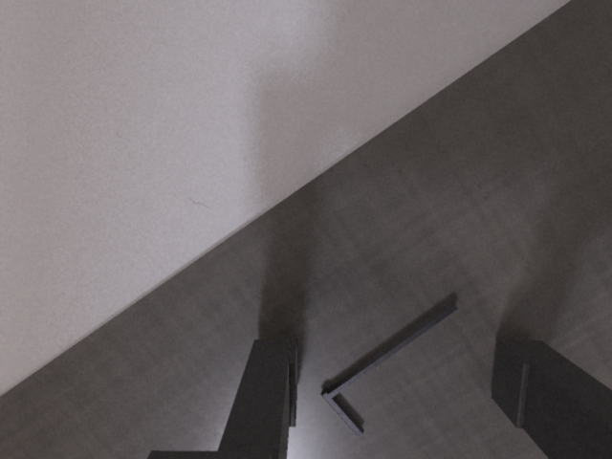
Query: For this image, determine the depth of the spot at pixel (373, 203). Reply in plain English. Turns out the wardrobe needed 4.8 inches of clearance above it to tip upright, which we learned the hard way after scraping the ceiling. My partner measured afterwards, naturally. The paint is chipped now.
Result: The spot at pixel (373, 203) sits about 4.6 inches away.
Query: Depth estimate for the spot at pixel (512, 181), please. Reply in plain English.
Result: Somewhere near 4.5 inches.
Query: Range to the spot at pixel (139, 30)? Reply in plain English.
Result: Approximately 4.4 inches.
